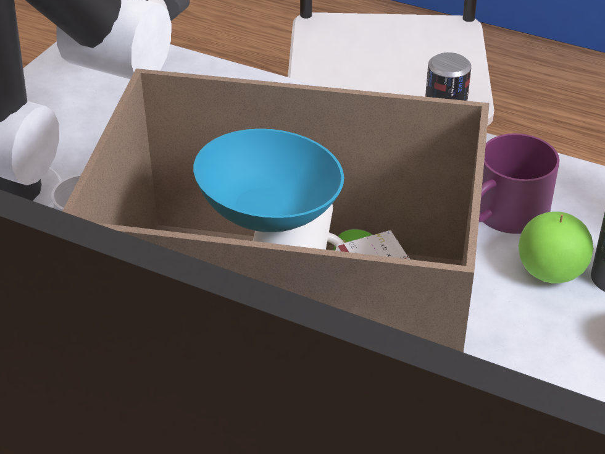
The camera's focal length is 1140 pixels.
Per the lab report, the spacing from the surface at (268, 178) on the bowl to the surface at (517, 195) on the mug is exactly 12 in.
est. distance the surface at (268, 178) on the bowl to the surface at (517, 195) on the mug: 12 in
